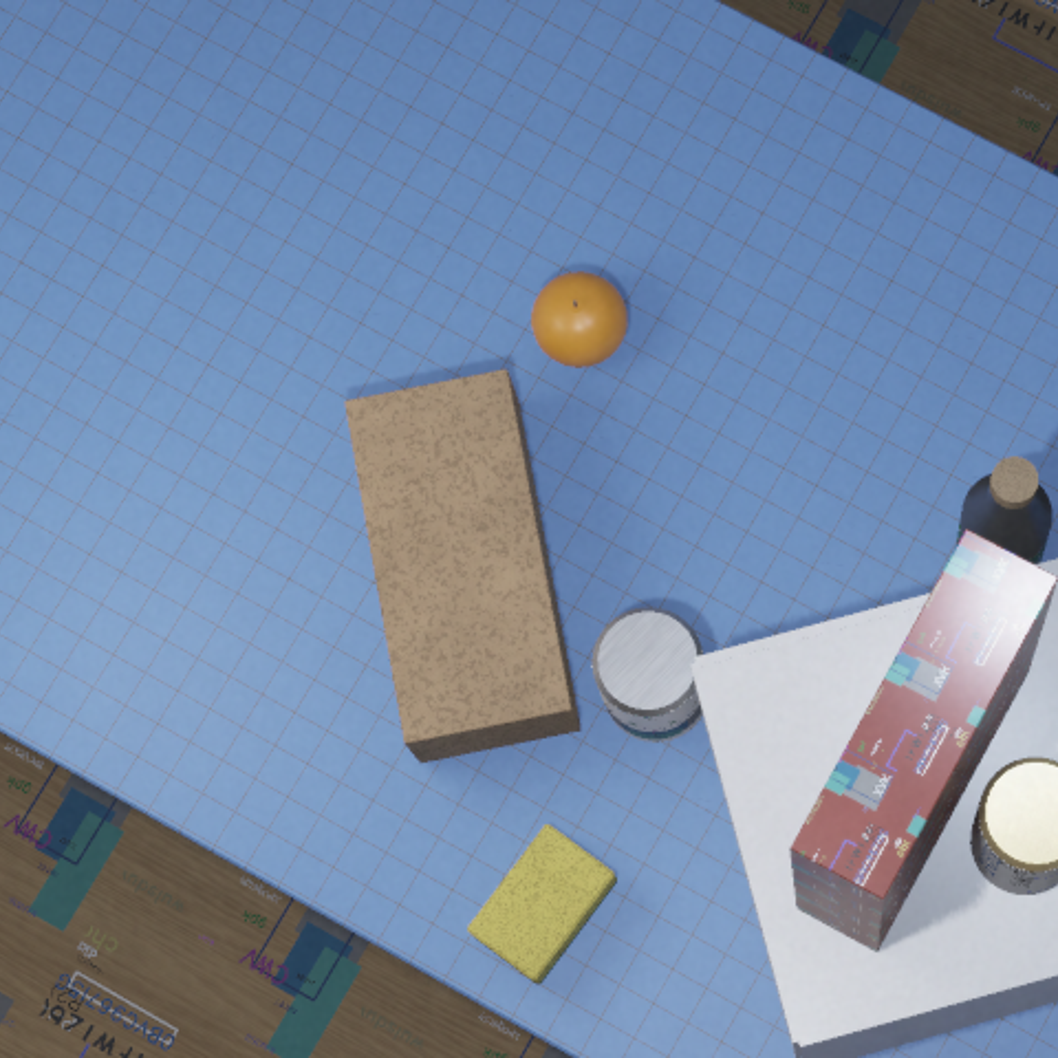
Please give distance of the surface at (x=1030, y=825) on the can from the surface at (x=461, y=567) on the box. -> Straight line: 0.51 meters.
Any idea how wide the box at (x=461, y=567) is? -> About 0.11 meters across.
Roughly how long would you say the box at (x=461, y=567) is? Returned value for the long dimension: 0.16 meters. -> 0.16 meters.
